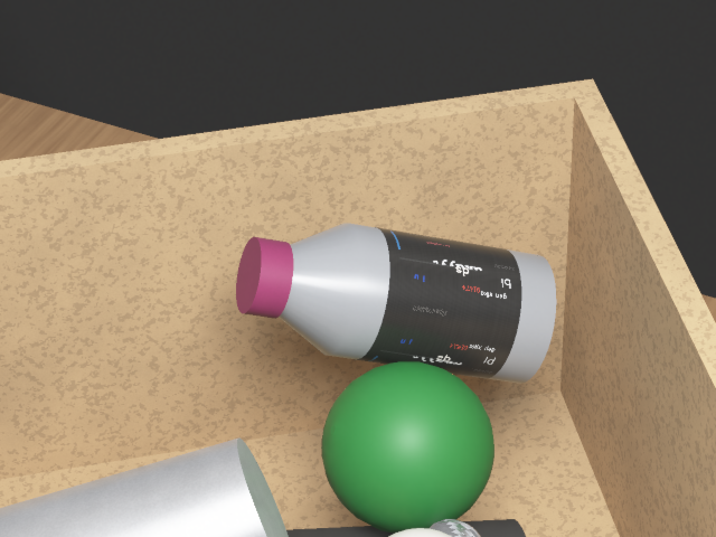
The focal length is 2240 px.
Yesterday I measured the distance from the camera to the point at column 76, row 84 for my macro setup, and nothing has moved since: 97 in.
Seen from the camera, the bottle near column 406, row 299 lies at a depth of 34 in.
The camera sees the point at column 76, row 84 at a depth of 97 in.
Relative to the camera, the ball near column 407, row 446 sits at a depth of 33 in.
